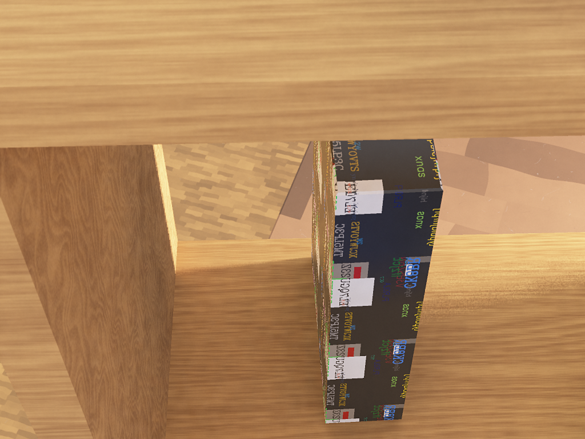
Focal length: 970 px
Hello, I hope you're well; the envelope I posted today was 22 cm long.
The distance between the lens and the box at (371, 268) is 38 cm.
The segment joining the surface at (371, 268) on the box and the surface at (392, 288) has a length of 1.7 cm.
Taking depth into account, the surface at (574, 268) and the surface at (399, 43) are 38.2 cm apart.
